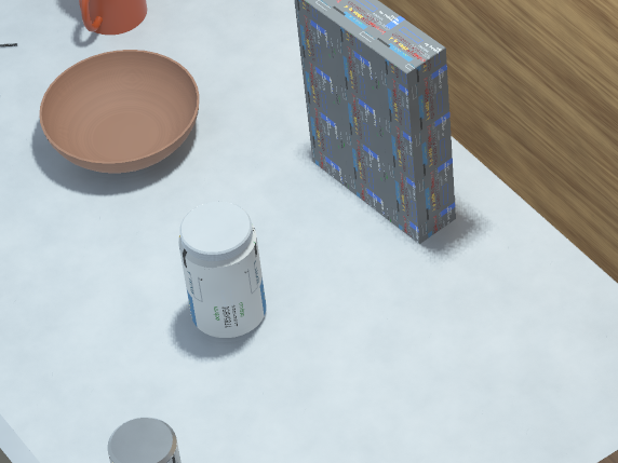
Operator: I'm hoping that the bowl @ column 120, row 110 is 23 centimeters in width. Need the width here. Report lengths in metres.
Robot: 0.2m.
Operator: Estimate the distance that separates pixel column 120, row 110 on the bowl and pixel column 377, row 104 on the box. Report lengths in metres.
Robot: 0.43m.
